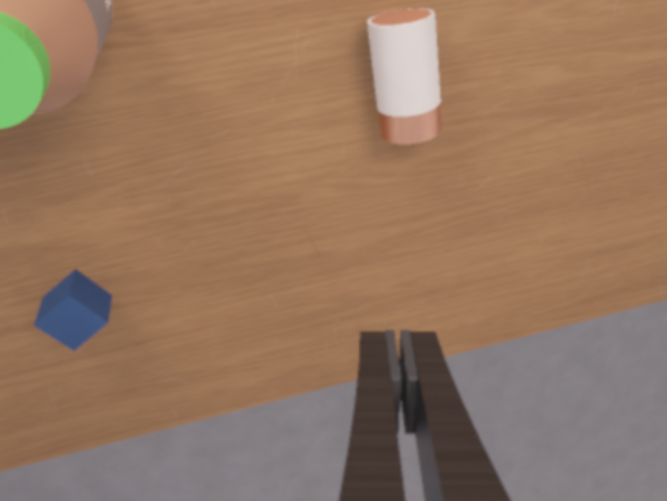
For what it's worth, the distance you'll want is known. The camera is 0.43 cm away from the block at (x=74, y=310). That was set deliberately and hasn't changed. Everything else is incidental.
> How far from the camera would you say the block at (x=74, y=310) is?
About 32.6 cm, going by the photo. Is 0.43 cm a typo?
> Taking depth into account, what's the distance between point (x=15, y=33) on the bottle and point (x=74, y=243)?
19.1 cm
